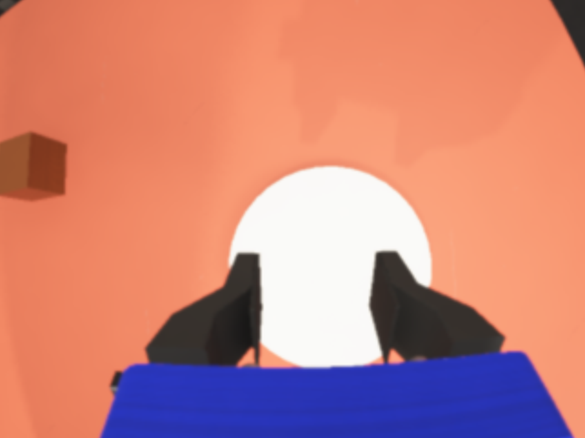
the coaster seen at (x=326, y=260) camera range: 18.1cm.
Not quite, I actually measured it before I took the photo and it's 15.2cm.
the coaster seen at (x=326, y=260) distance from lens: 15.2cm.
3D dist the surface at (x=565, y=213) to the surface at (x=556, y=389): 7.2cm.
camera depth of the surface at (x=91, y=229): 17.9cm.
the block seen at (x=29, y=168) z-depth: 16.1cm.
